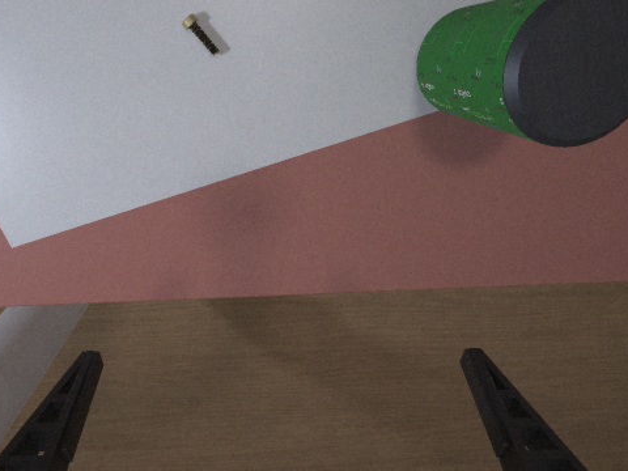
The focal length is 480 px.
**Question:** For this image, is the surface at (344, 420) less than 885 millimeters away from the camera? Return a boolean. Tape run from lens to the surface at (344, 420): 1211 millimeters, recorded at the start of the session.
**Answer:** false

